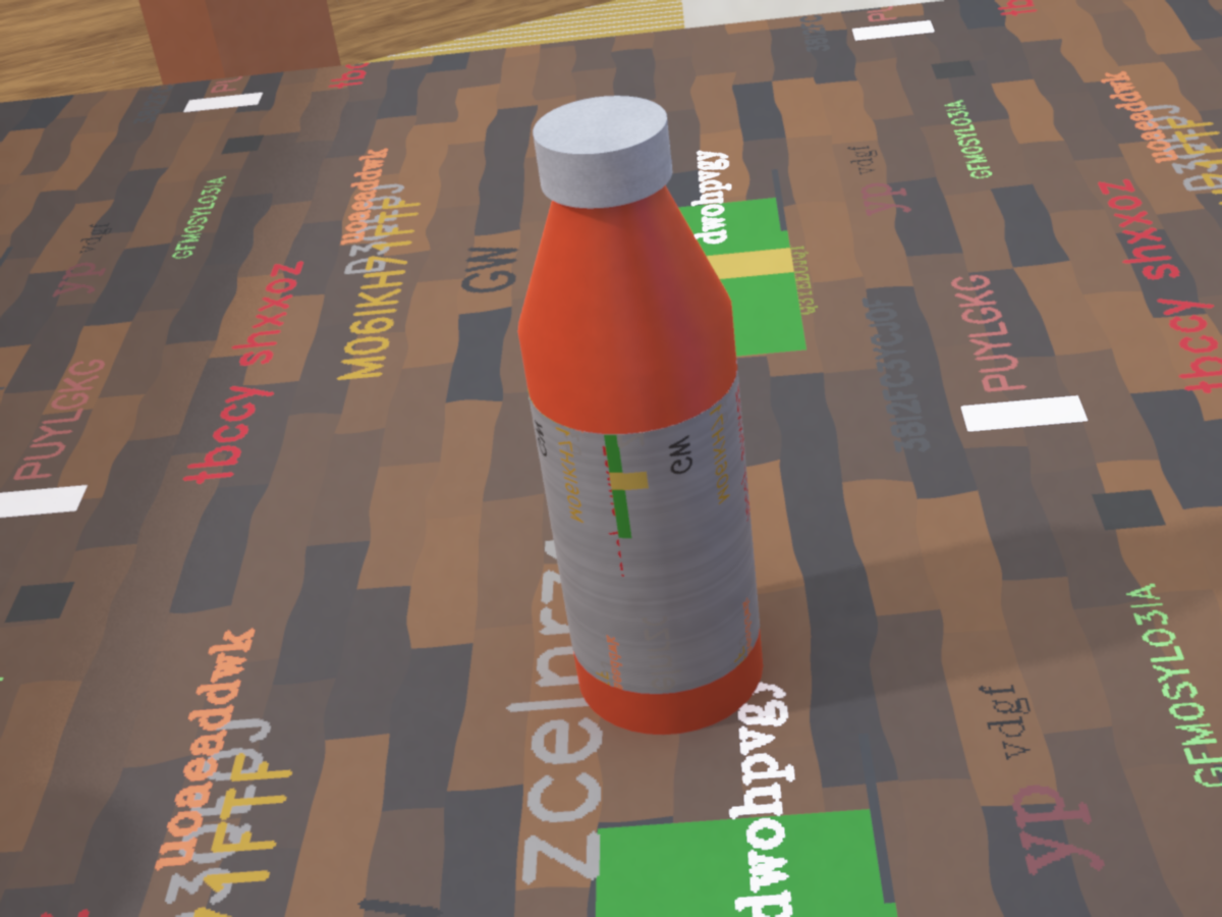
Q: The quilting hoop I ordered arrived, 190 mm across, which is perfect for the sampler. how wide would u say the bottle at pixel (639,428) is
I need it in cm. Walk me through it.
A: Depth ≈ 40.4 cm
Endpoints: (534, 425), (741, 405)
Size in the image = √((741 - 534)² + (425 - 405)²) = 208 px
Focal length ≈ 1680 px
Real size = depth × size in the image / focal length = 40.4 × 208 / 1680 = 5.0 cm
